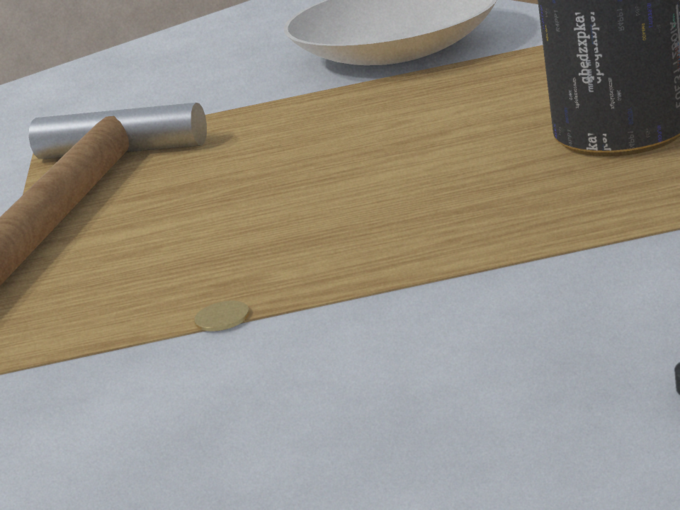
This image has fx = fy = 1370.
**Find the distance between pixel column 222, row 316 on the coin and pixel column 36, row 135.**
29 cm

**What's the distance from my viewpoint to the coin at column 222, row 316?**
63 cm

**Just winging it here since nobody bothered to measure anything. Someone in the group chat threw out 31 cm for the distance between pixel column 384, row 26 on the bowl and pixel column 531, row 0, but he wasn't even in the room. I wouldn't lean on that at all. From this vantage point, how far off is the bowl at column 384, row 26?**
100 cm

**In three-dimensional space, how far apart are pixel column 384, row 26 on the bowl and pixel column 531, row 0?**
247 cm

